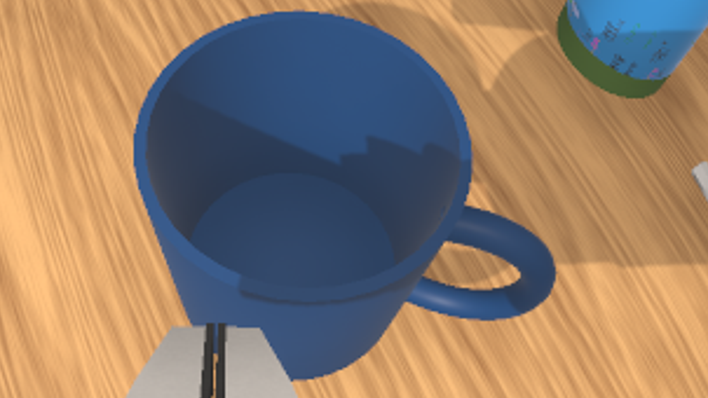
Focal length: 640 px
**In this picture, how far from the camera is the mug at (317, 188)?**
Approximately 24 cm.

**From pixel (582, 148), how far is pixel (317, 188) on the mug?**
My estimate is 12 cm.

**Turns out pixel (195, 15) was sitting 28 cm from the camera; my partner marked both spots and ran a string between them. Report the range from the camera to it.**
That's 28 cm.

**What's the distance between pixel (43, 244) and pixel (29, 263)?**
1 cm

